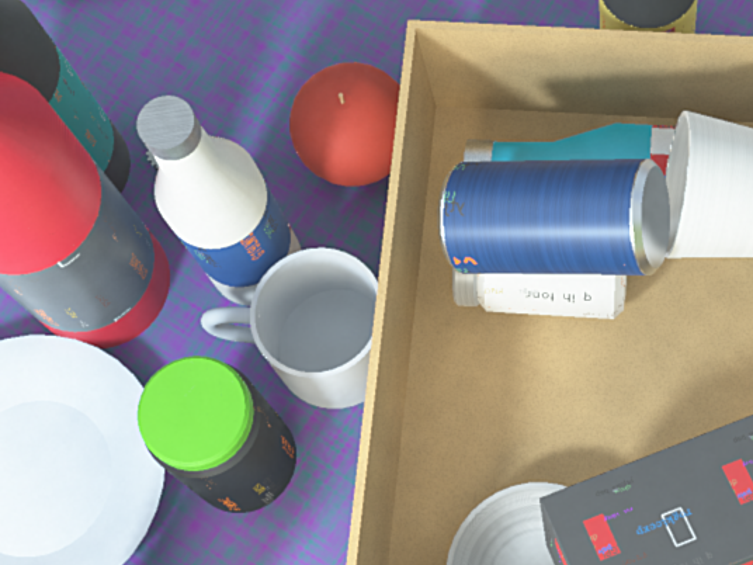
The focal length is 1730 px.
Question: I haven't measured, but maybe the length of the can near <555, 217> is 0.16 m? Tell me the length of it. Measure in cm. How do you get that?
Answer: Depth: about 98.8 cm
Edges: (437, 217), (669, 217)
Size in the image = 669 - 437 = 232 px
Physical size = depth * size in the image / focal length = 98.8 * 232 / 1730 = 13.2 cm
